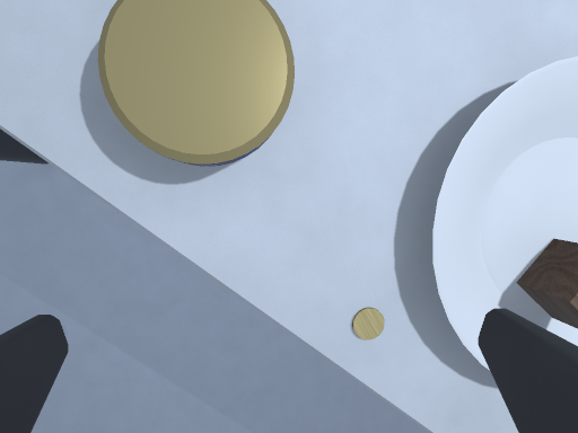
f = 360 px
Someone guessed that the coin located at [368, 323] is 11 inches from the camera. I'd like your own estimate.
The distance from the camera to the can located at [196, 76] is 6 inches.
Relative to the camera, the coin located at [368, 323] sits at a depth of 8 inches.
